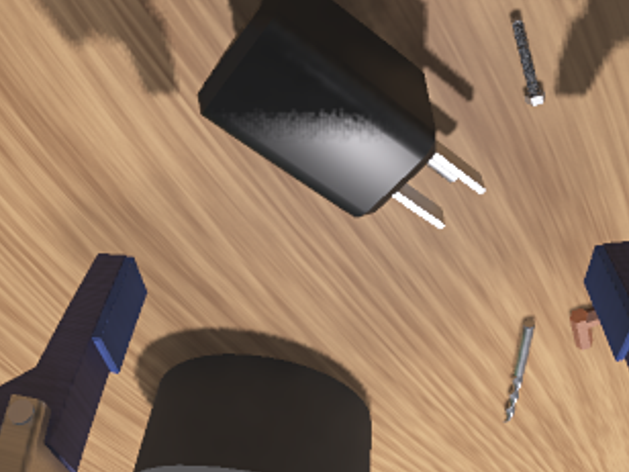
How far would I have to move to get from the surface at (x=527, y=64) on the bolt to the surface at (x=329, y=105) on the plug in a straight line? ~6 centimetres
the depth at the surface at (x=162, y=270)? Its depth is about 18 centimetres.
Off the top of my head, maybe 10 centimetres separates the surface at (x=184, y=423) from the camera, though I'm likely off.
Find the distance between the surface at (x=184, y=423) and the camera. The depth is 18 centimetres.
